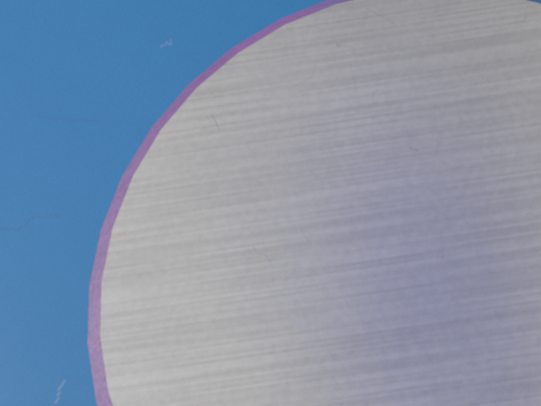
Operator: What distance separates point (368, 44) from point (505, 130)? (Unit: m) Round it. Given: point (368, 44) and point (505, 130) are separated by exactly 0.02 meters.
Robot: 0.02 meters
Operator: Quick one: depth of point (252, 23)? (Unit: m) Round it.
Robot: 0.33 meters from the camera.
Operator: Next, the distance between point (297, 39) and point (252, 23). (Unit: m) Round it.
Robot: It comes to 0.14 meters.
